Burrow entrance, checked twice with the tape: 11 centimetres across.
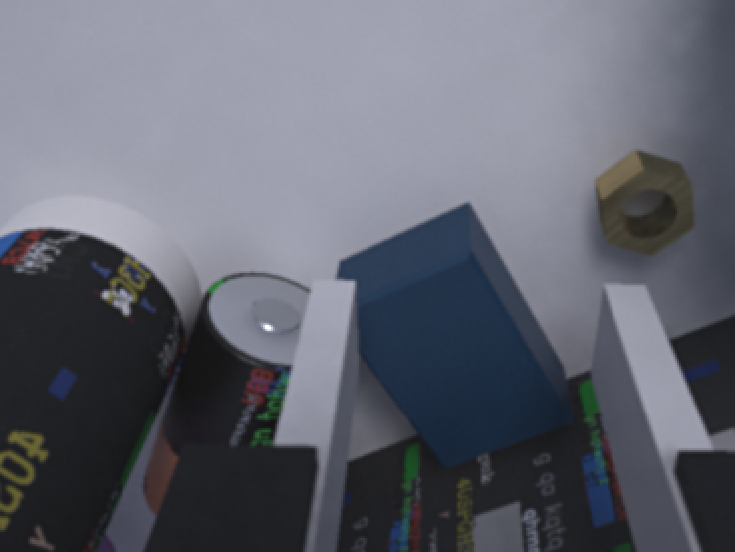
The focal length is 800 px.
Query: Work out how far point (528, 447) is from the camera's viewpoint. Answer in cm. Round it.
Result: 20
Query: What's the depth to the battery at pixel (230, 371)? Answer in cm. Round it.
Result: 18
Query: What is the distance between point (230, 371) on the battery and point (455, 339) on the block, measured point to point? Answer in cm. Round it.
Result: 5
